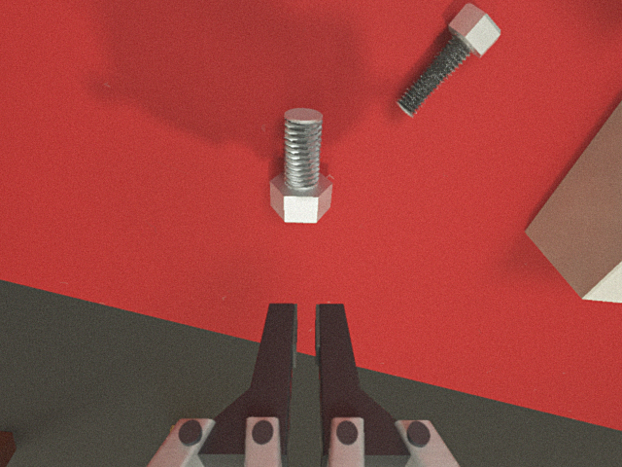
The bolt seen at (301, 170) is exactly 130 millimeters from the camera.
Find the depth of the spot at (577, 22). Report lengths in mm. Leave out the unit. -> 116
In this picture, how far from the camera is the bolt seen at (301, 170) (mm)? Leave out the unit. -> 130
